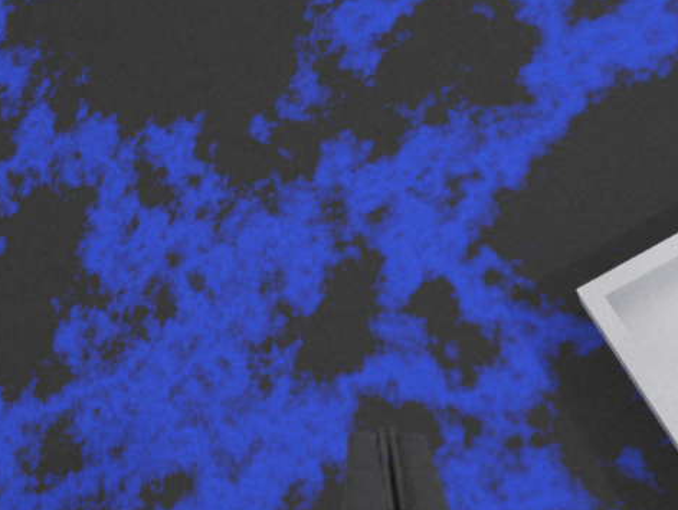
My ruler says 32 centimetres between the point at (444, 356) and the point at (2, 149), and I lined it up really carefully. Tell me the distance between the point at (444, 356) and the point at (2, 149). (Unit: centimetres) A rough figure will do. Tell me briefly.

From what you told me, 32 centimetres.

